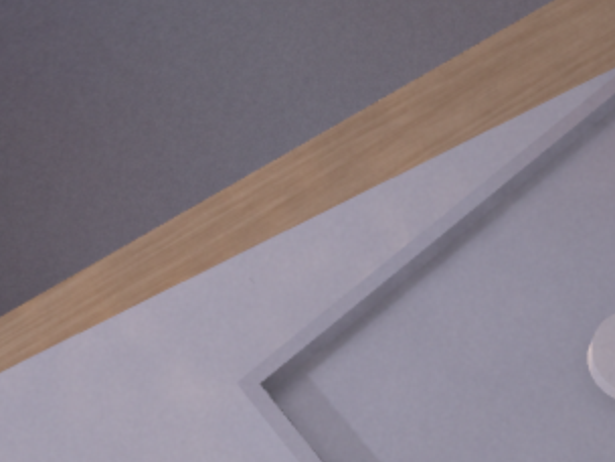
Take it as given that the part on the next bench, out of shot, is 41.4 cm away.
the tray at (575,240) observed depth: 29.5 cm.
